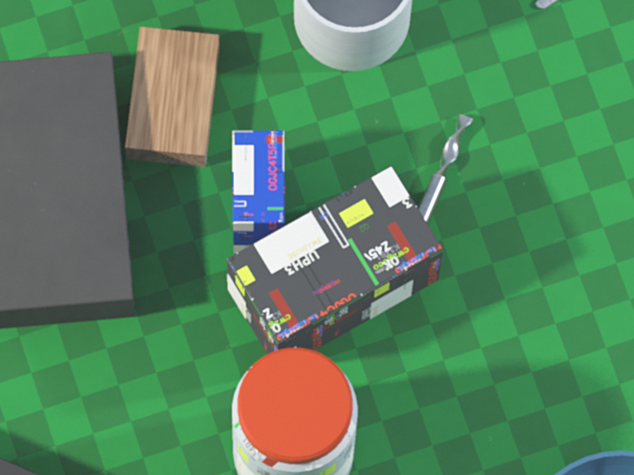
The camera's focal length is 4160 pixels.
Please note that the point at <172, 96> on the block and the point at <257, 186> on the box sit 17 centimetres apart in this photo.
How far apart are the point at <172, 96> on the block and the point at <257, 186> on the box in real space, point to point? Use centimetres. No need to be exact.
17 centimetres
